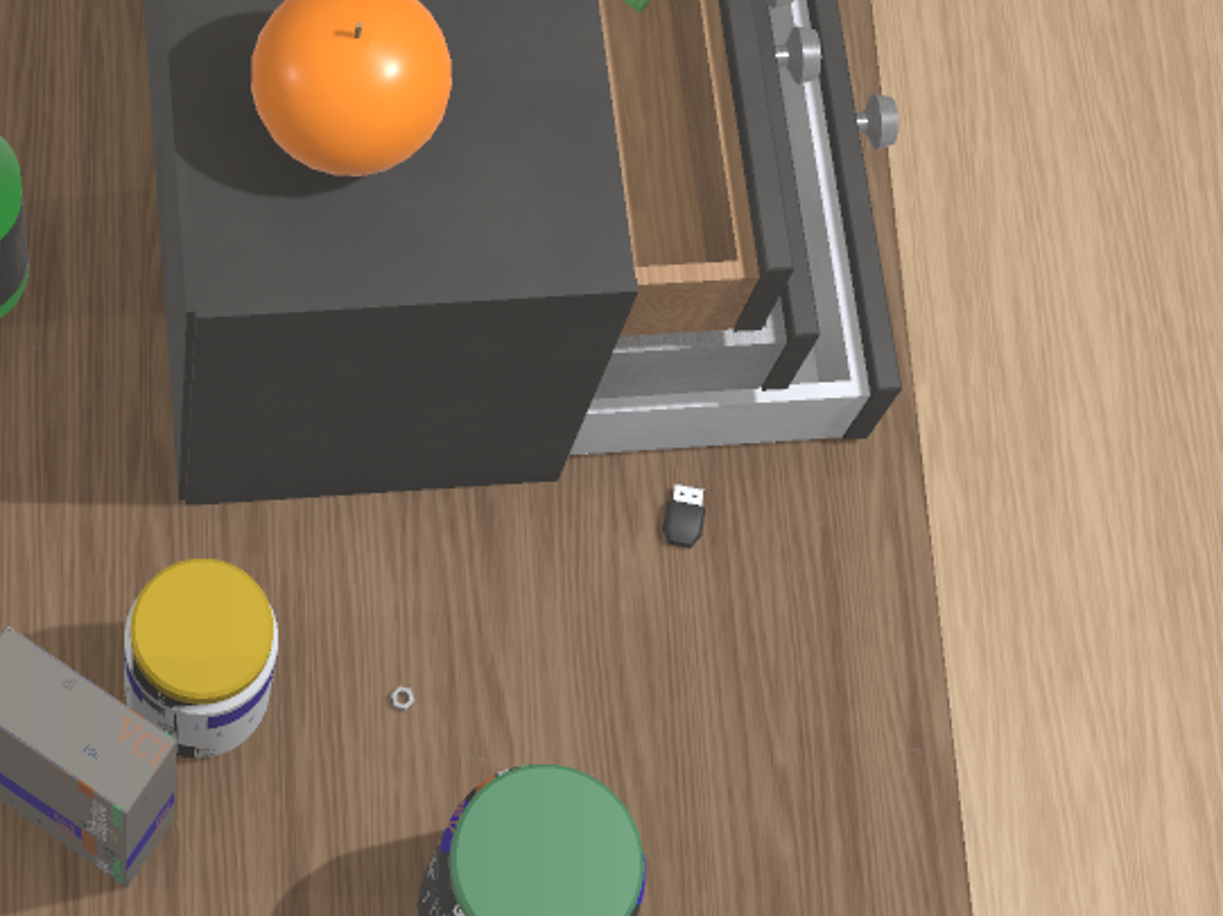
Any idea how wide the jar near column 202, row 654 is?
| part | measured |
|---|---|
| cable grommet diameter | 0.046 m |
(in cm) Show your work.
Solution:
Depth ≈ 133.8 cm
Endpoints: (125, 658), (274, 658)
Size in the image = 274 − 125 = 149 px
Focal length ≈ 3080 px
Actual size = depth × size in the image / focal length = 133.8 × 149 / 3080 = 6.5 cm
